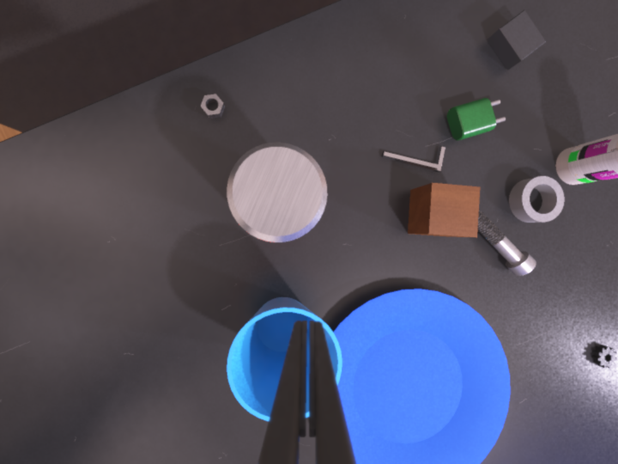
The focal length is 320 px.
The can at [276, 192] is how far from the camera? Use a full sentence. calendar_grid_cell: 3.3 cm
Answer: The depth of the can at [276, 192] is 20.6 cm.
